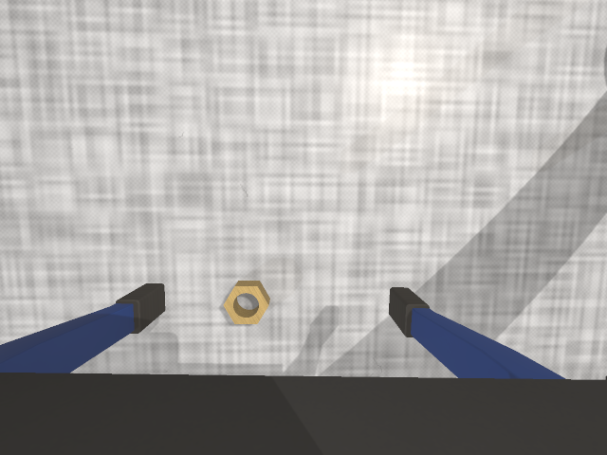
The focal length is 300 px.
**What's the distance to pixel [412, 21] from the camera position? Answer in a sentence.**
It's roughly 191 millimeters from the lens.

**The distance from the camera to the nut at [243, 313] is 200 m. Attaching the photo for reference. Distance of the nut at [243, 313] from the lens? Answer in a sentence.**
About 200 millimeters, going by the photo. Is 200 m a typo?

